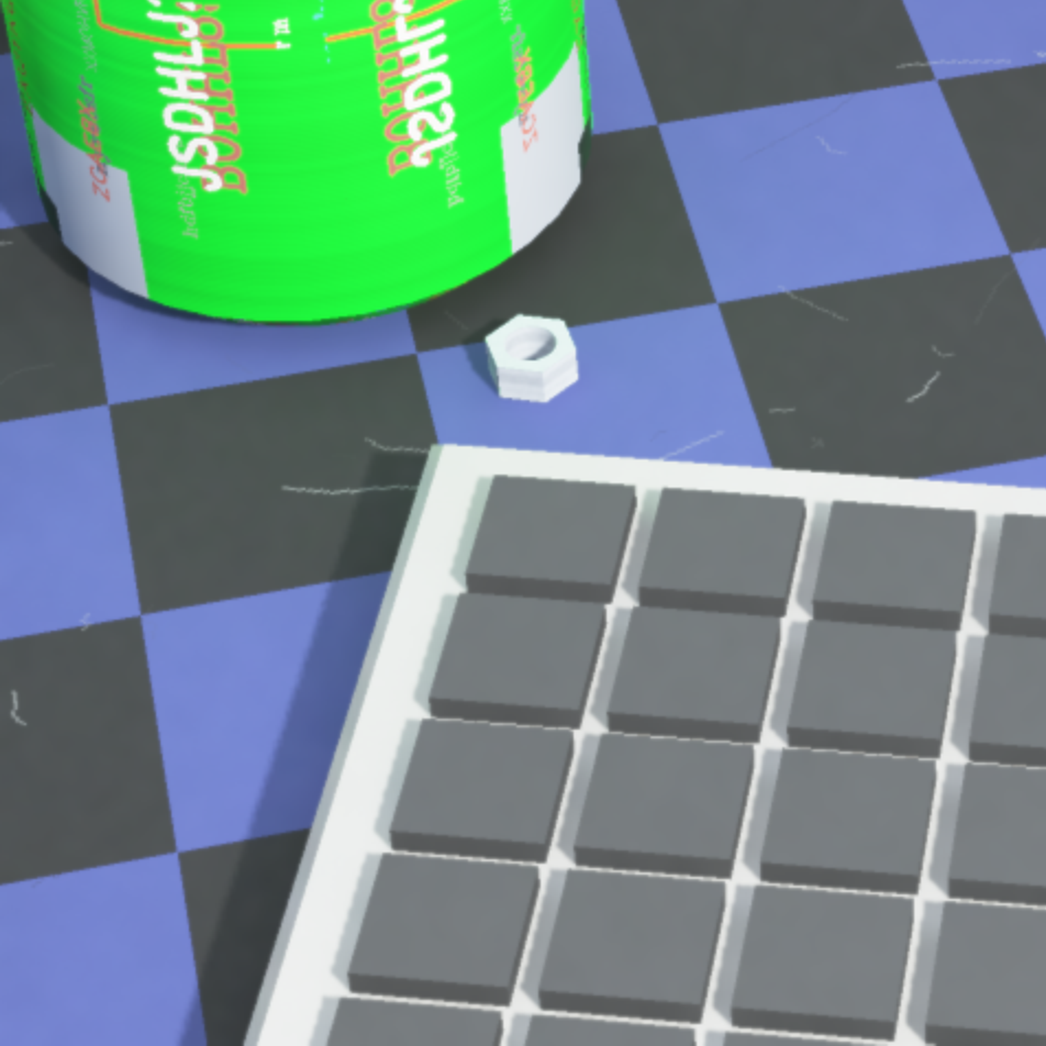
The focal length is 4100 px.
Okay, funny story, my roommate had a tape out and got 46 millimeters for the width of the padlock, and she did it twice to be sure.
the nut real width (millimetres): 10
